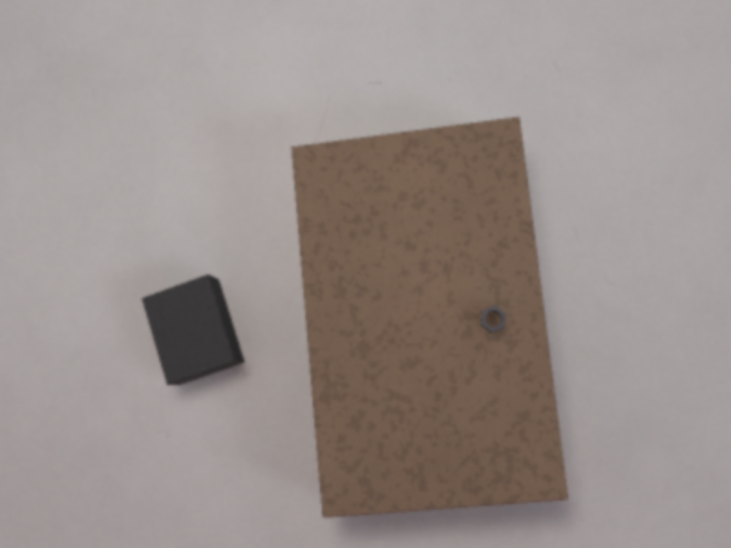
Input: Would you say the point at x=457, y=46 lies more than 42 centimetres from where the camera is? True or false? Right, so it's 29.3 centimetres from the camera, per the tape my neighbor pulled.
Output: False.
